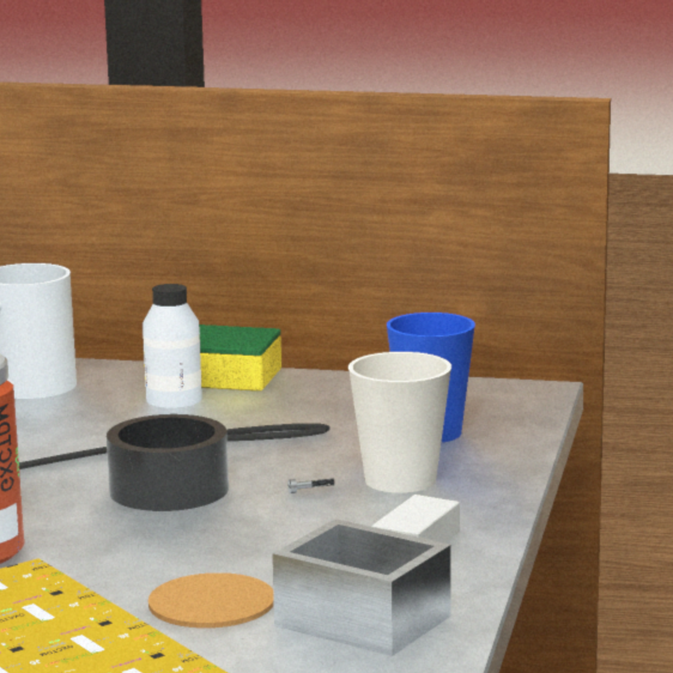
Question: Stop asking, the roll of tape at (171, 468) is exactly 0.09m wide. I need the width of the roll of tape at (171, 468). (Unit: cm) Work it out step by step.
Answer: Physical span = 9.0 cm (given)
Answer: 9.0 cm
